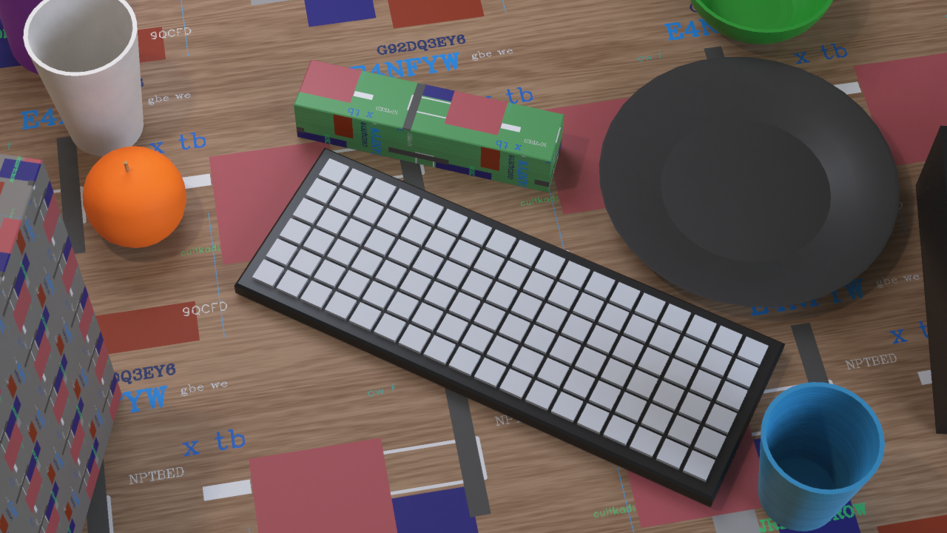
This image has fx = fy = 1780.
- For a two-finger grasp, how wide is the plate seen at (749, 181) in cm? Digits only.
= 21.4
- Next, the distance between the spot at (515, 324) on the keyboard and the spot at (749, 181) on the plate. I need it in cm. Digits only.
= 21.4
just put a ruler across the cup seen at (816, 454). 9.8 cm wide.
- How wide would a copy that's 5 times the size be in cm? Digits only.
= 49
